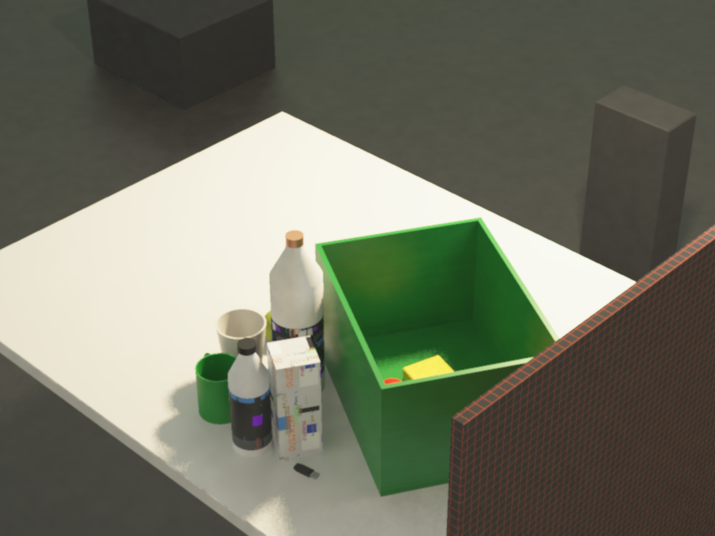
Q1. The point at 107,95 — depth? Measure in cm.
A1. around 524 centimeters

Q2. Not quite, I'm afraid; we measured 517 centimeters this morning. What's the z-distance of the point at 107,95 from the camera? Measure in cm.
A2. 517 centimeters

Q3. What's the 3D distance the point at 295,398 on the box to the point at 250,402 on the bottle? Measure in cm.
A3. around 7 centimeters

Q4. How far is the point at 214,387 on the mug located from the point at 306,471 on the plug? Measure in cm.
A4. around 21 centimeters

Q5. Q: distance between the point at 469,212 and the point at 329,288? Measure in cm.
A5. around 61 centimeters

